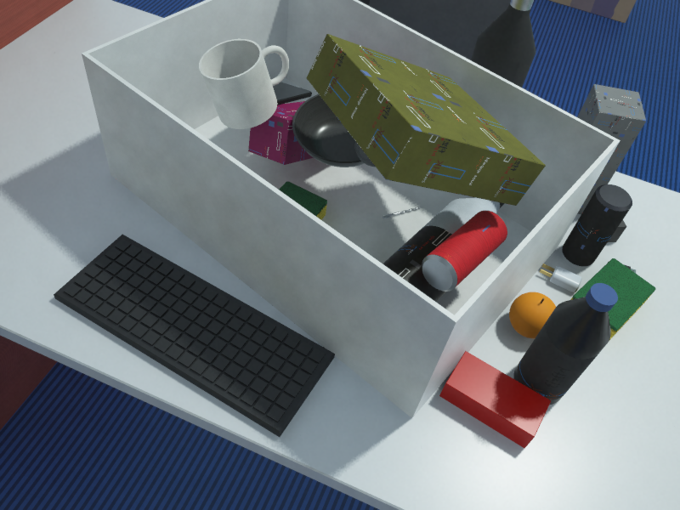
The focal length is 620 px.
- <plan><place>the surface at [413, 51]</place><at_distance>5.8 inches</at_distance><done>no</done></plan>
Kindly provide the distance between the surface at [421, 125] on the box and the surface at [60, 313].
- They're about 20.8 inches apart.
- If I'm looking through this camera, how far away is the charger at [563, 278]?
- Close to 36.6 inches.
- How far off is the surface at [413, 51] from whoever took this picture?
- Depth: 37.8 inches.
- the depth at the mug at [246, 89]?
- It's roughly 33.3 inches from the lens.
